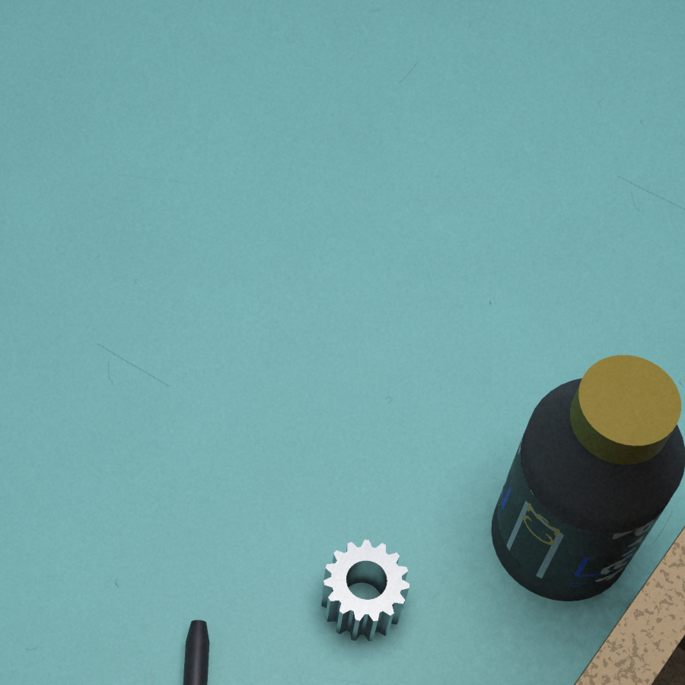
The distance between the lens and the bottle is 0.429 m.
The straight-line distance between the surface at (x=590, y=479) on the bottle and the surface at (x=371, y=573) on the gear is 0.096 m.
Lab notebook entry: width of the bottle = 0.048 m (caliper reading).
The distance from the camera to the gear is 0.495 m.
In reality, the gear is 0.028 m wide.
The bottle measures 0.048 m across.
